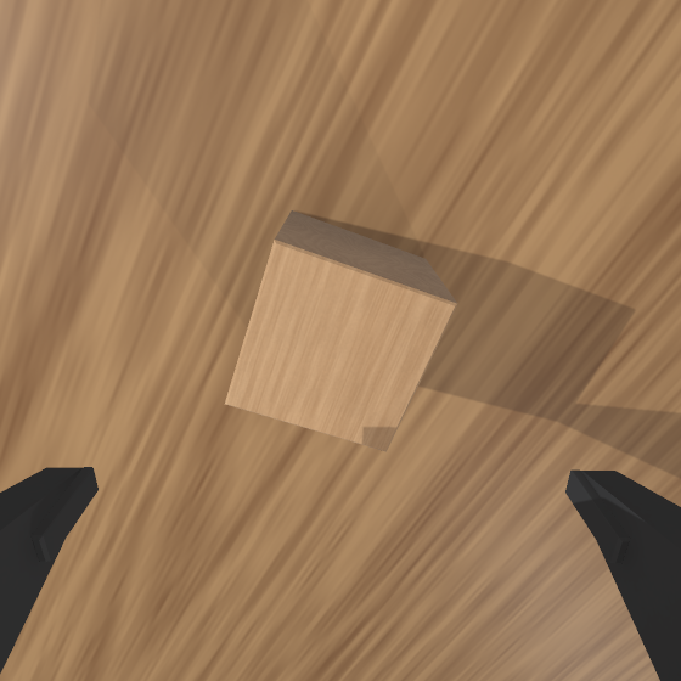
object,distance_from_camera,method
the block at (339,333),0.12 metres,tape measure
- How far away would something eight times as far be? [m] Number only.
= 0.96
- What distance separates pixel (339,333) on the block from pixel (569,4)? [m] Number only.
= 0.113
